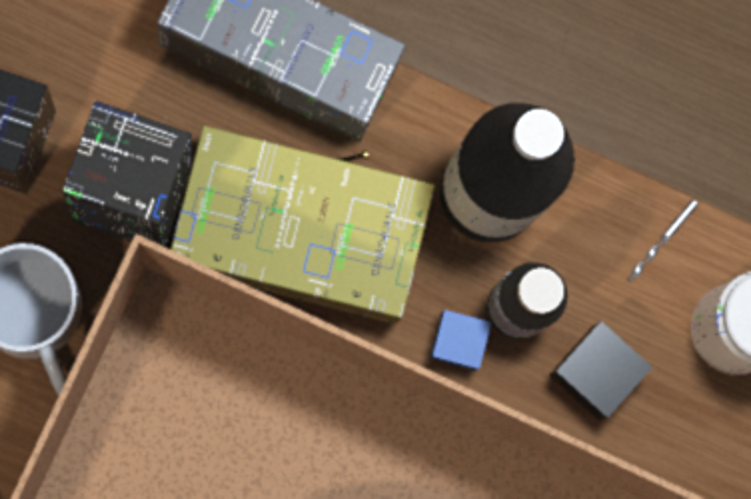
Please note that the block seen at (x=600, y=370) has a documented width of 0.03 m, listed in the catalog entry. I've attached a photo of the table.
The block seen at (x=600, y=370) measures 0.03 m across.
